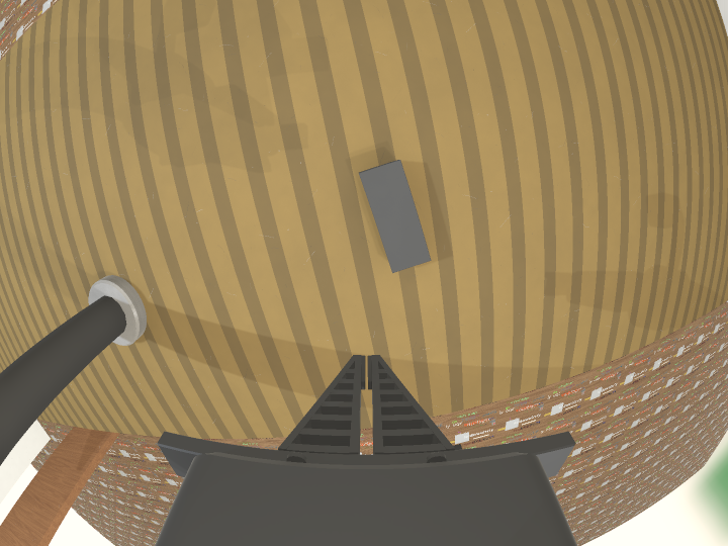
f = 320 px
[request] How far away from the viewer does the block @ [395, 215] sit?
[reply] About 26.4 centimetres.
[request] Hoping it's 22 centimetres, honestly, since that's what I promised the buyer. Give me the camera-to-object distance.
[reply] About 26.4 centimetres.
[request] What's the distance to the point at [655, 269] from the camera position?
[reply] About 31.7 centimetres.
